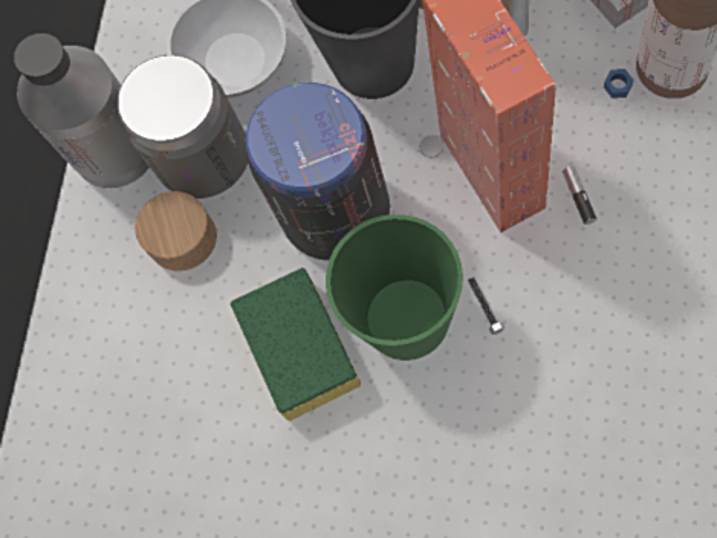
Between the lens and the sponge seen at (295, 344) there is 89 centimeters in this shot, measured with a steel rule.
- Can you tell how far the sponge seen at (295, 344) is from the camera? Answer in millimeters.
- 890 mm from the camera.
